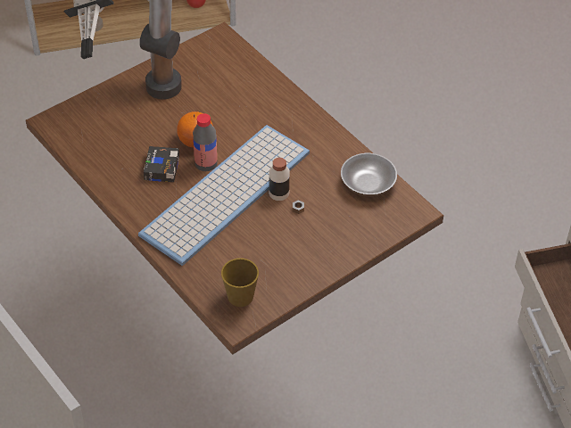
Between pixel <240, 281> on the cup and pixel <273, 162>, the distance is 0.29 m.
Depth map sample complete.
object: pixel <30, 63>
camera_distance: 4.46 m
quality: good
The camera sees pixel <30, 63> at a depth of 4.46 m.
